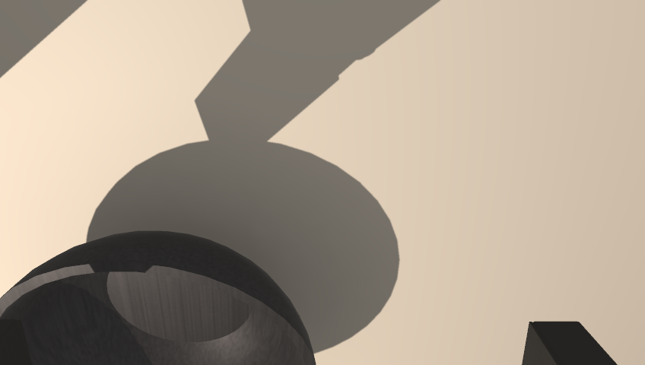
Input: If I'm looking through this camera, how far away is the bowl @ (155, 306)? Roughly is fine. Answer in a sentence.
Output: The depth is 7 inches.
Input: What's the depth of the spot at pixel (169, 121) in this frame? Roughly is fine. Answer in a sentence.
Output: It's about 5 inches away.
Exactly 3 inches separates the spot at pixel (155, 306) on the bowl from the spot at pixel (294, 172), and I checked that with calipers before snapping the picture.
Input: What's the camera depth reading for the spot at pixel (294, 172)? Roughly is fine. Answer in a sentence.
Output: The depth is 6 inches.
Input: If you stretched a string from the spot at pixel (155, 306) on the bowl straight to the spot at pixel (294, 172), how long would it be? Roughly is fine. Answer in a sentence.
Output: I get 3 inches.
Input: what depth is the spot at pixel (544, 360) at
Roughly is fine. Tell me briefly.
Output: 4 inches from the camera.
